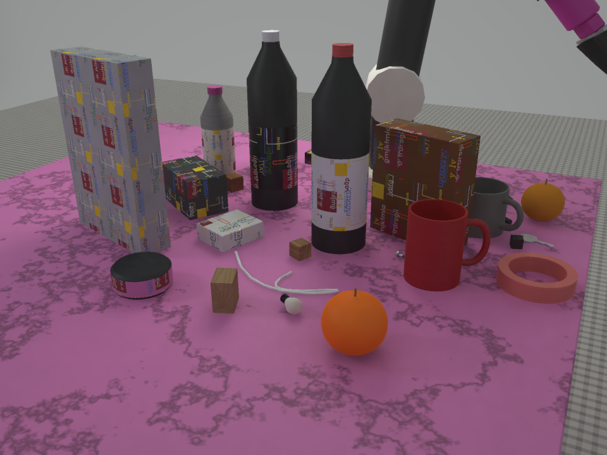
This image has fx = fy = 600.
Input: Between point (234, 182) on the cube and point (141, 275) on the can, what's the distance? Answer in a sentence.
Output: Measured point to point, point (234, 182) on the cube and point (141, 275) on the can are 41.2 centimeters apart.
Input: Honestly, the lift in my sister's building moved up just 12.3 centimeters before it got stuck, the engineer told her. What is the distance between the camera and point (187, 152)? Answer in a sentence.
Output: The range from the camera to point (187, 152) is 142.5 centimeters.
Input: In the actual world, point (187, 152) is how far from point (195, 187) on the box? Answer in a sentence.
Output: In the real scene, point (195, 187) on the box and point (187, 152) are separated by 41.1 centimeters, point to point.
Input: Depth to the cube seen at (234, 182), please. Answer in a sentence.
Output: The depth of the cube seen at (234, 182) is 117.6 centimeters.
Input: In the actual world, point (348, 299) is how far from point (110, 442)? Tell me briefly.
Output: Straight-line distance, point (348, 299) to point (110, 442): 28.9 centimeters.
